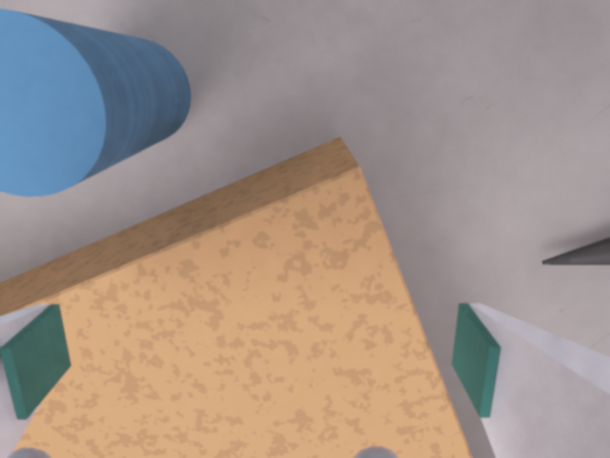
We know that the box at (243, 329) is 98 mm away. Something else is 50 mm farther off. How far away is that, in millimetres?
148 mm.
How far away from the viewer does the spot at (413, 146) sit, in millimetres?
128 mm.
